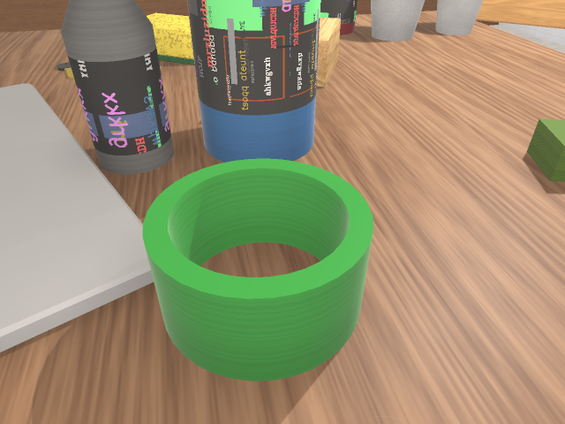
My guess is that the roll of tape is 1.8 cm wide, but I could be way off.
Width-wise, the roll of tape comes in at 8.7 cm.
